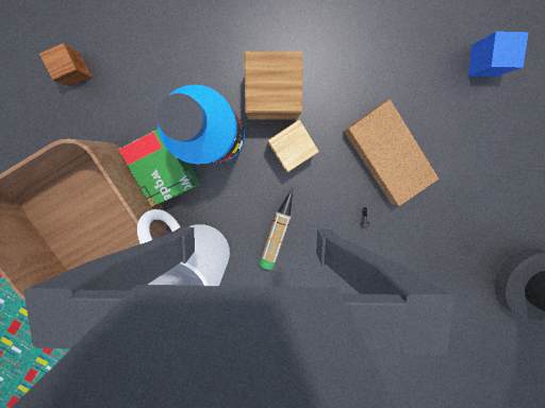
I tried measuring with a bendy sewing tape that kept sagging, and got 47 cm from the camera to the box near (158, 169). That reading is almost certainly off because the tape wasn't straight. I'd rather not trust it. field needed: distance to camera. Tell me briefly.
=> The camera sees the box near (158, 169) at a depth of 29.2 cm.
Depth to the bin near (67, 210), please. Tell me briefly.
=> Seen from the camera, the bin near (67, 210) lies at a depth of 32.9 cm.
